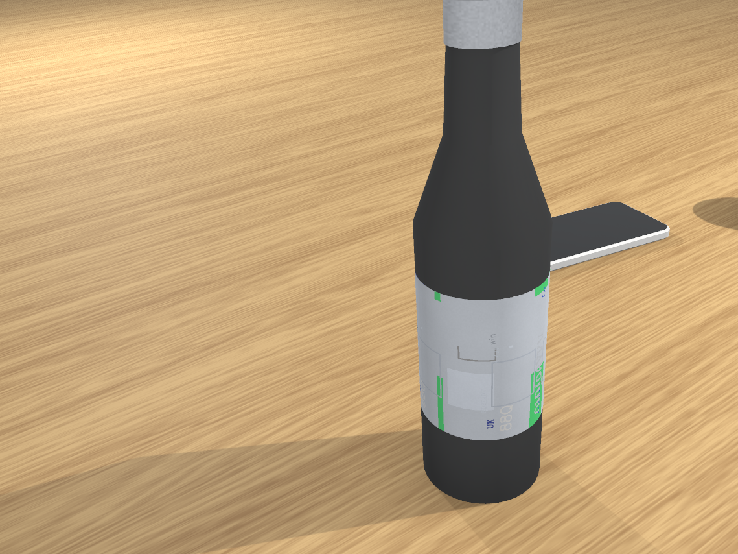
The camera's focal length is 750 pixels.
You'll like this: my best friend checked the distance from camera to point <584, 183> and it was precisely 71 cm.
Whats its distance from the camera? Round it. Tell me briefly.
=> 71 cm from the camera.
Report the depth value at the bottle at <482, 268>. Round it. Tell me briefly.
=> Depth: 30 cm.
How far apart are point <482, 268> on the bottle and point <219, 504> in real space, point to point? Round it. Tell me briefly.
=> 18 cm
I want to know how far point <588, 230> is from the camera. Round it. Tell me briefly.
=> 60 cm from the camera.
